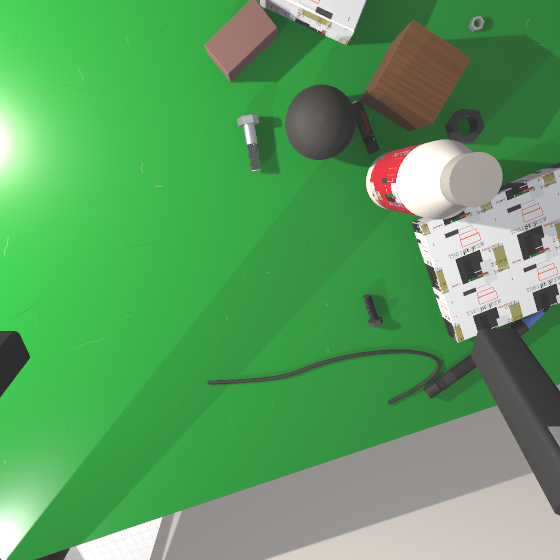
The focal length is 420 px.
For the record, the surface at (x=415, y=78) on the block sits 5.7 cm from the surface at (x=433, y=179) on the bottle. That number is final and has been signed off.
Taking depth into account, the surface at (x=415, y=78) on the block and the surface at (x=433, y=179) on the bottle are 5.7 cm apart.
